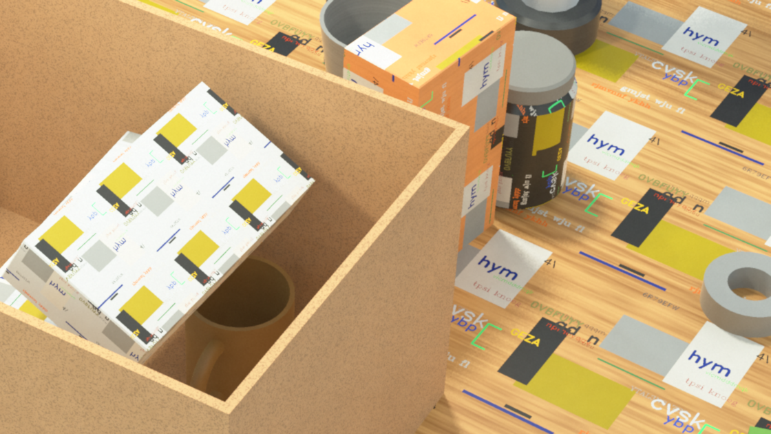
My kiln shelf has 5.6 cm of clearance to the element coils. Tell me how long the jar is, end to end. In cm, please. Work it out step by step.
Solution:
Depth ~ 147.6 cm
Edges: (529, 207), (548, 36)
Span in pixels = sqrt((548 - 529)**2 + (207 - 36)**2) = 172 px
Focal length ~ 2150 px
True span = depth * span in pixels / focal length = 147.6 * 172 / 2150 = 11.8 cm
